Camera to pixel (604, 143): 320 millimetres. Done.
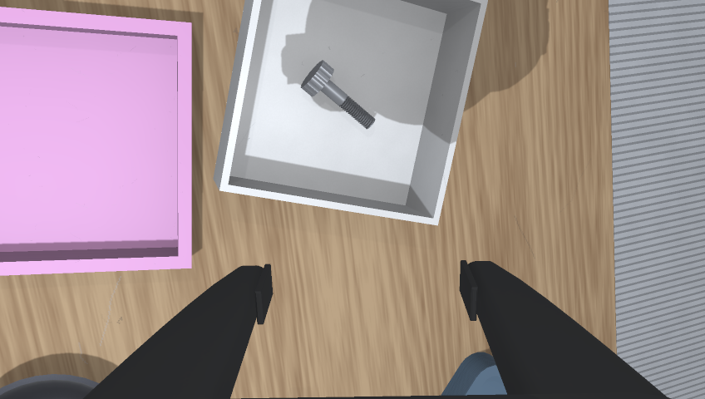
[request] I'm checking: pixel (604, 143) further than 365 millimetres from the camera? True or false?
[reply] false
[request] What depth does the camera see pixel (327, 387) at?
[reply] 294 millimetres
